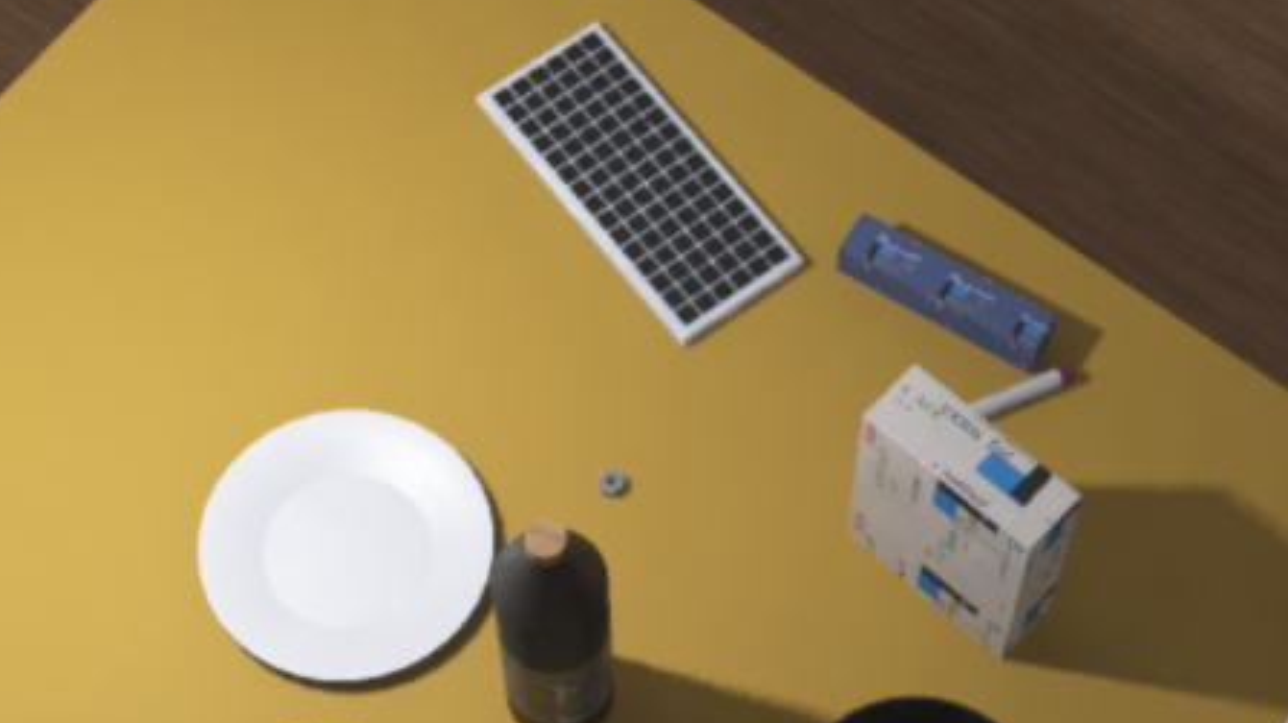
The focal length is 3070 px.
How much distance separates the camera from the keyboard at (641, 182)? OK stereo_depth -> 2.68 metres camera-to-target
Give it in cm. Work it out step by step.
Distance = 268.0 cm (as stated)
There's nothing to calculate: the depth is 268.0 cm.
